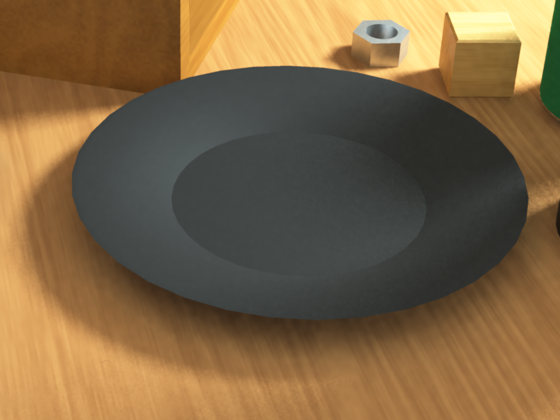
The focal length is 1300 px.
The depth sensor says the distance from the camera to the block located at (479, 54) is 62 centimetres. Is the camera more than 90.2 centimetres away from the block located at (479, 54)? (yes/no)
No.
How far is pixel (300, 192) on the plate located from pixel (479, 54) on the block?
About 12.8 centimetres.
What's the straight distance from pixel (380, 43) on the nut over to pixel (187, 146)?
About 12.9 centimetres.
